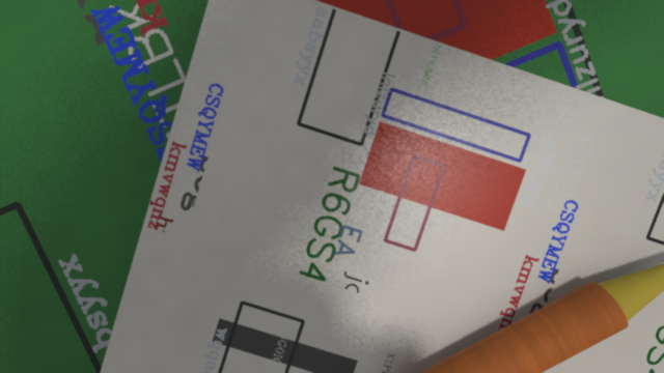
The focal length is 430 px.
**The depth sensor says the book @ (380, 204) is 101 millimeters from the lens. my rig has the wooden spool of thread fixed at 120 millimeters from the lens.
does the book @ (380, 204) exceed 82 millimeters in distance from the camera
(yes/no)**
Yes.

